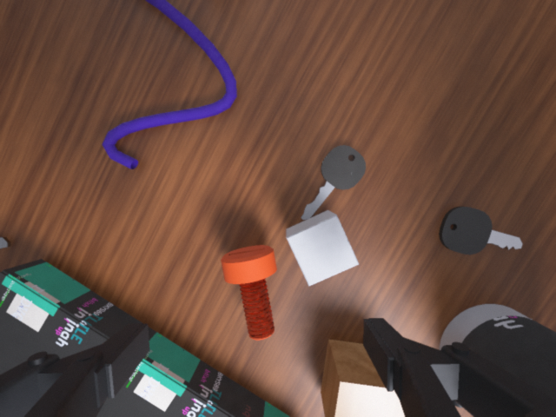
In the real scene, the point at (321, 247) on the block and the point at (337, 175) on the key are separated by 4.7 cm, point to point.
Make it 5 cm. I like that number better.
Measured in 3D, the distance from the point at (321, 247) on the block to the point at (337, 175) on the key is 4.7 cm.
